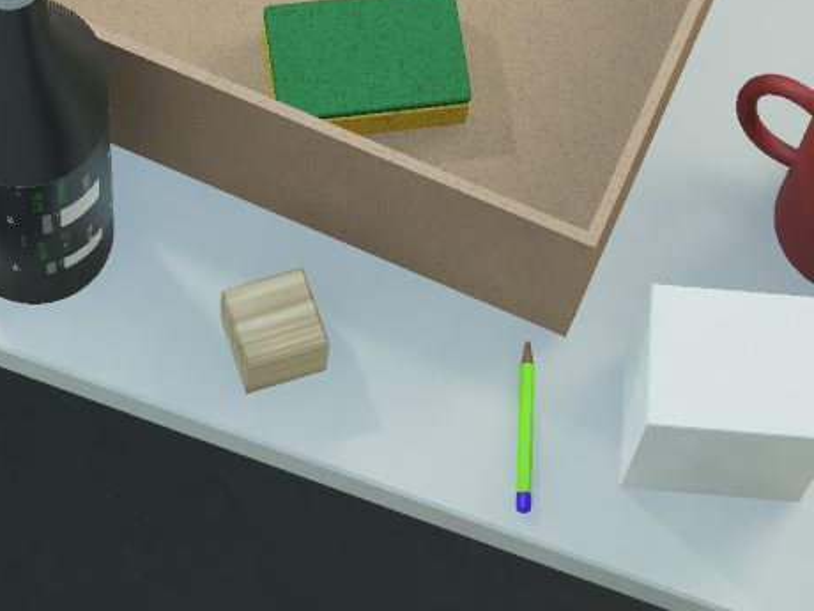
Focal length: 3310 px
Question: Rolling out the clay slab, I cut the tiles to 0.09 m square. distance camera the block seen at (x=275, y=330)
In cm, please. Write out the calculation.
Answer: True size: about 4.4 cm
Endpoints: (231, 344), (320, 315)
Apparent size = sqrt((320 - 231)^2 + (344 - 315)^2) = 94 px
Distance = focal length * true size / apparent size = 3310 * 4.4 / 94 = 154.9 cm
